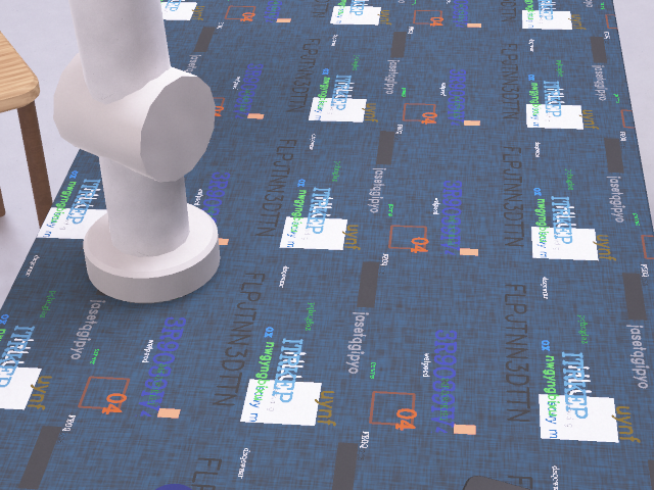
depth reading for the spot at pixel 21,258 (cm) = 234.9
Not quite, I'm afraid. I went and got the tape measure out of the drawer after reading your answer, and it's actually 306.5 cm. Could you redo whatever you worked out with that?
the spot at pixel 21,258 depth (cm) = 306.5
